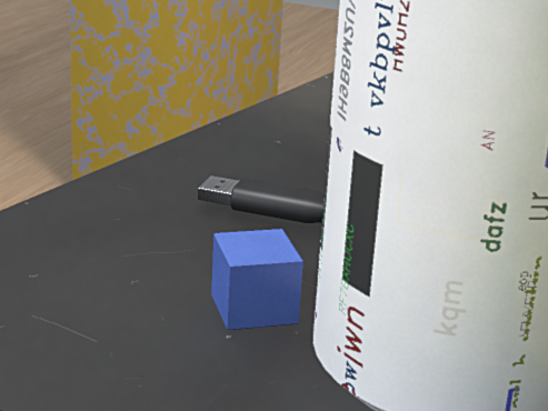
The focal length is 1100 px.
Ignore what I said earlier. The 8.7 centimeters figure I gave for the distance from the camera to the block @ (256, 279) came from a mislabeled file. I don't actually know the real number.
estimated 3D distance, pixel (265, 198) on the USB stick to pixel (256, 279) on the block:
7.3 centimeters.
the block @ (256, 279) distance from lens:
29 centimeters.
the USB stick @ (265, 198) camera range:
36 centimeters.
